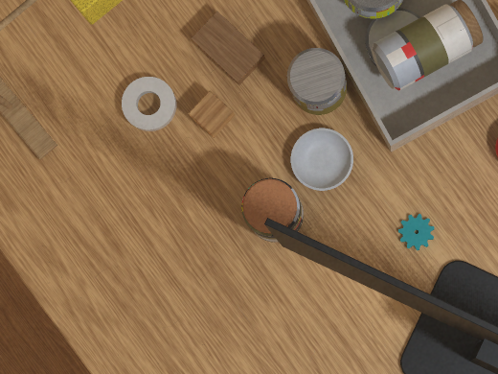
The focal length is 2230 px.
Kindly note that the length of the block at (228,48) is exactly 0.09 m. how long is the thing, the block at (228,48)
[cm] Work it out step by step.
Real size = 9.0 cm (given)
No estimate is needed, so the answer is 9.0 cm.
